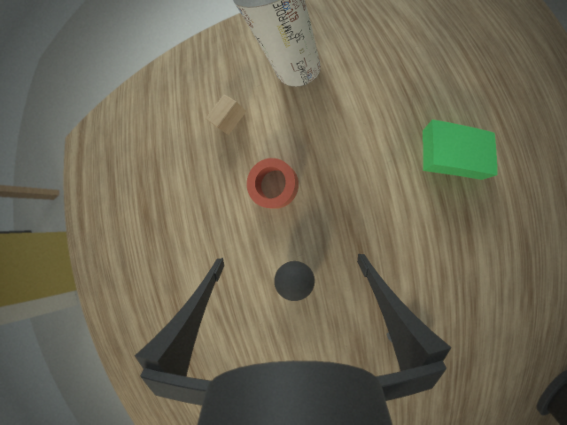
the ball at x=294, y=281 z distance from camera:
20.6 cm.
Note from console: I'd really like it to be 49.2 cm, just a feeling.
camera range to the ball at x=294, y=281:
20.6 cm.
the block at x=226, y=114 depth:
23.8 cm.
